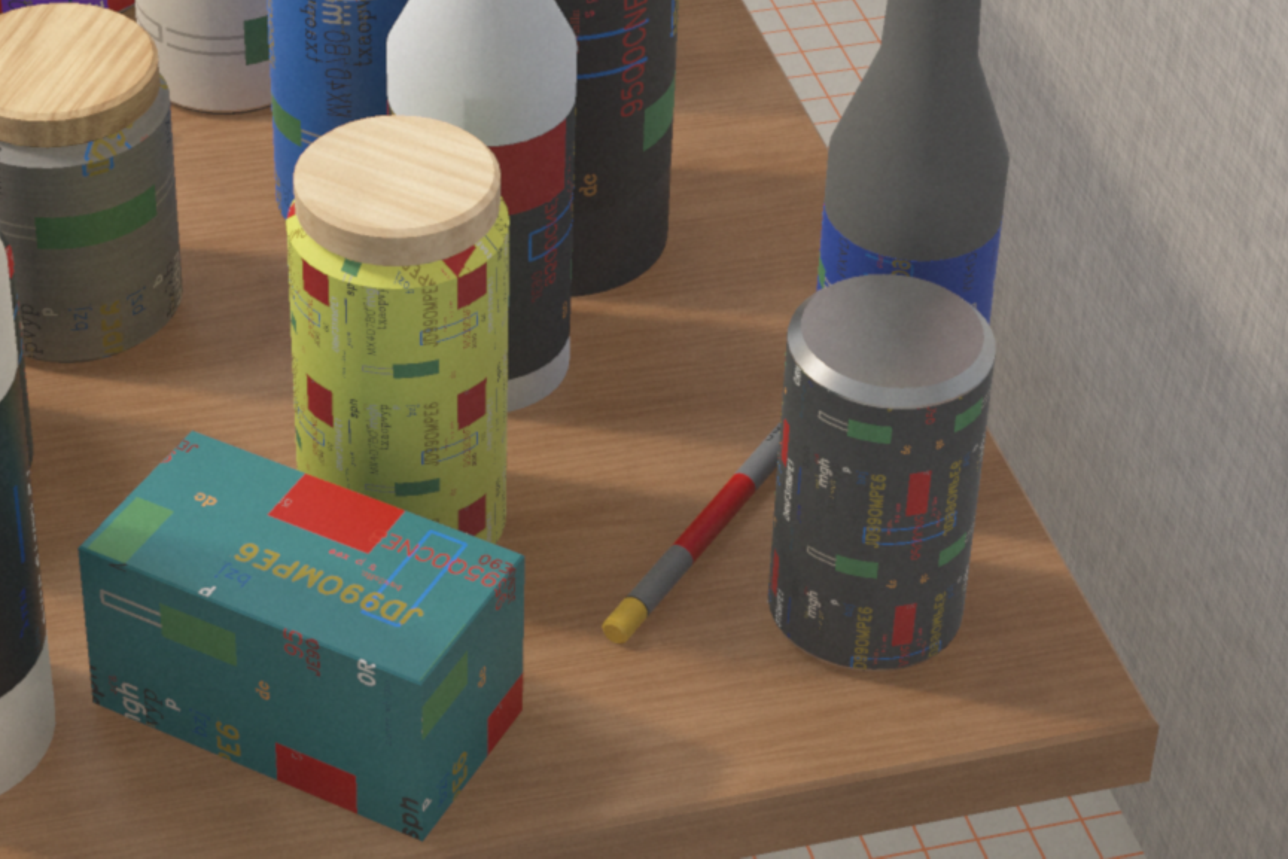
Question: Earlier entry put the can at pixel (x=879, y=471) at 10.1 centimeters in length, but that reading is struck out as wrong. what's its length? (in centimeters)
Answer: 13.3

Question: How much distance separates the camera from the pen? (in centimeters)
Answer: 109.8

